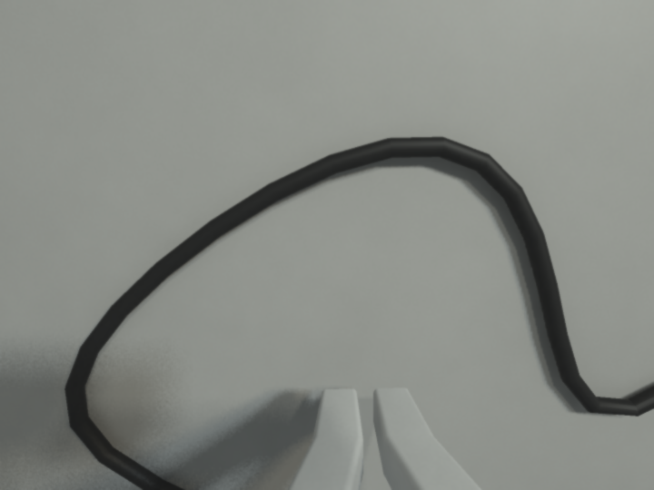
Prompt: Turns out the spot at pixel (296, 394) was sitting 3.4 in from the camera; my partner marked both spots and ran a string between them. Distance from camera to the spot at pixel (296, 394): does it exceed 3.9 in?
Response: No.

